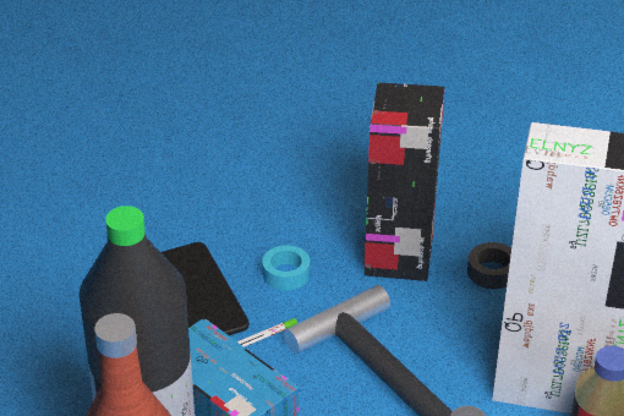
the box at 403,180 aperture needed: 0.2ft
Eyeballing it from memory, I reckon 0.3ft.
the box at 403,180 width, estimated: 0.2ft
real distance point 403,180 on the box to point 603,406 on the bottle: 1ft
